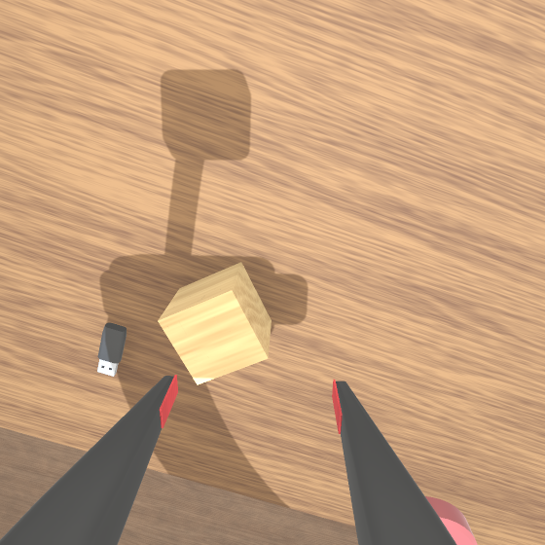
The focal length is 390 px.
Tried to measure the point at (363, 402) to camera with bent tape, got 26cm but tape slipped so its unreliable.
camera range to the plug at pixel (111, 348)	26cm
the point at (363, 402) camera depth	28cm
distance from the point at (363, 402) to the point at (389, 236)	12cm
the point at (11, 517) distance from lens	164cm
